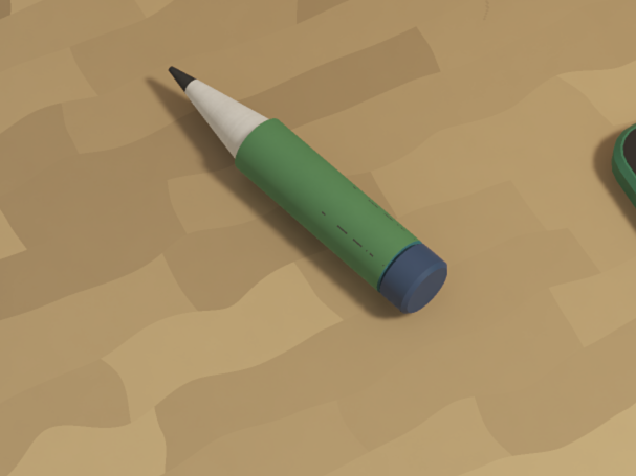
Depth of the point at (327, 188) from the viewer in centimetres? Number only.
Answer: 54
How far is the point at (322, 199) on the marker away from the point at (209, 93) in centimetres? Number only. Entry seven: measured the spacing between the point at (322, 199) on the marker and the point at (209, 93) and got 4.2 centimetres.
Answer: 4.2
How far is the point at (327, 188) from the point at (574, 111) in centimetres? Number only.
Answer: 7
